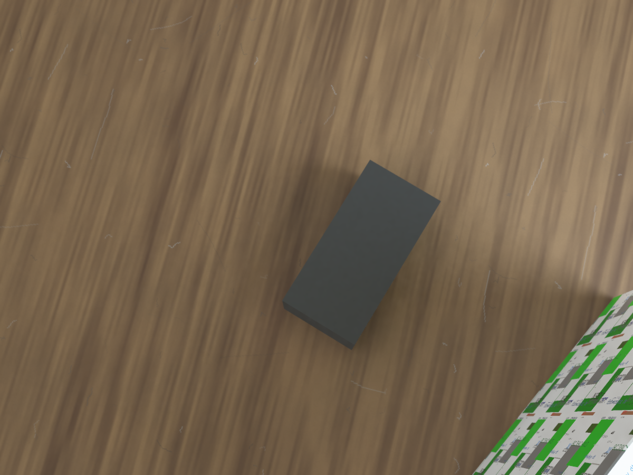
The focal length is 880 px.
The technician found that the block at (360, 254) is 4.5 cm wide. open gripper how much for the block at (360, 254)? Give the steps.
Real size: about 4.5 cm (from the question)
No estimate is needed, so the answer is 4.5 cm.
